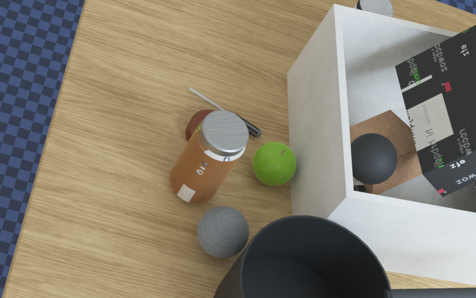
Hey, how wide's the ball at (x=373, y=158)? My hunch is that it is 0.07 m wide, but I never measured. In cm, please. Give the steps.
Distance from the camera ≈ 140.2 cm
Edges: (351, 160), (397, 157)
Apparent size = √((397 − 351)² + (160 − 157)²) = 46 px
Focal length ≈ 1100 px
True size = distance from the camera × apparent size ÷ focal length = 140.2 × 46 ÷ 1100 = 5.9 cm
